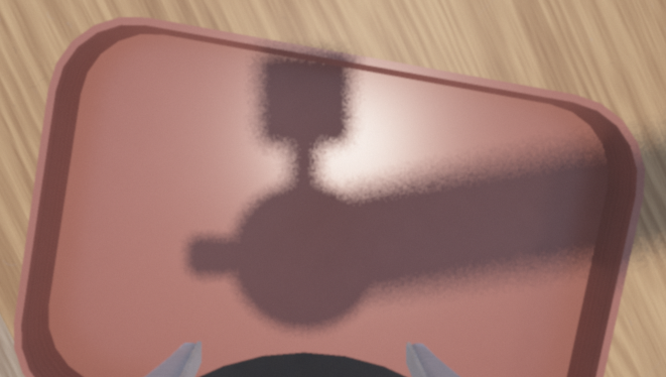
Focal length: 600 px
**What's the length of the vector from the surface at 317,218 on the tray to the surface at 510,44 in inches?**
The segment joining the surface at 317,218 on the tray and the surface at 510,44 has a length of 4.6 inches.

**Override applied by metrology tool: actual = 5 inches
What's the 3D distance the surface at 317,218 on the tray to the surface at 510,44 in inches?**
Measured in 3D, the distance from the surface at 317,218 on the tray to the surface at 510,44 is 5 inches.

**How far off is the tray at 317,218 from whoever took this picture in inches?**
Along the camera's viewing axis, the tray at 317,218 is 11.8 inches out.

